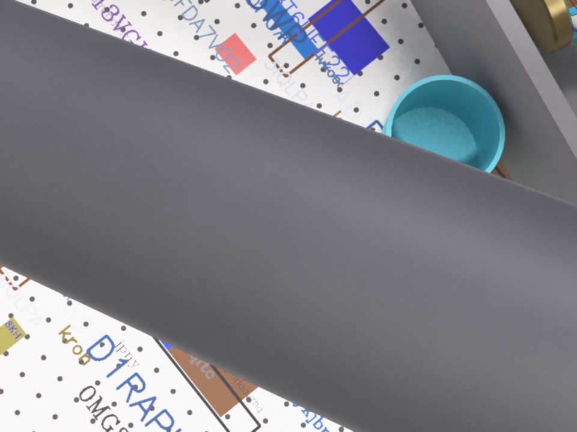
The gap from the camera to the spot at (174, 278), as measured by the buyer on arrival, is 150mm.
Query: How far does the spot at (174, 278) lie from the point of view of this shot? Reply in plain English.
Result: The range from the camera to the spot at (174, 278) is 150mm.
